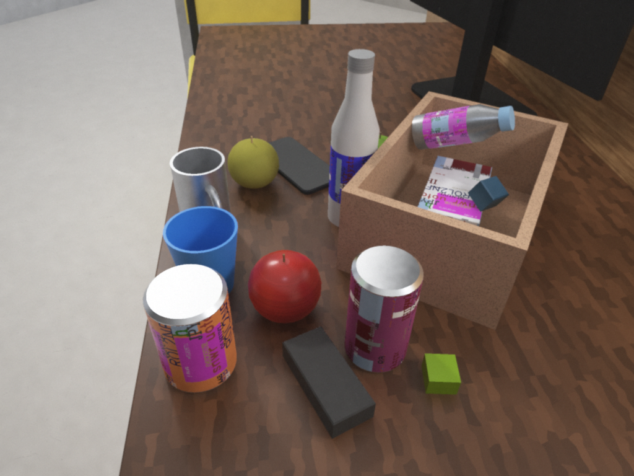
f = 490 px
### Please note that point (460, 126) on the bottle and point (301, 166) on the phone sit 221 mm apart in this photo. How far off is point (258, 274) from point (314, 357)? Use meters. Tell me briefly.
0.088 m

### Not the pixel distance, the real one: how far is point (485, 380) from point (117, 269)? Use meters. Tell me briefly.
It comes to 1.121 m.

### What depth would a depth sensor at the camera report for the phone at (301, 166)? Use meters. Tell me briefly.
It's 0.661 m away.

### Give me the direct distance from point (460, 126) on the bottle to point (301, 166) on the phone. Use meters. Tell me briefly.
I get 0.221 m.

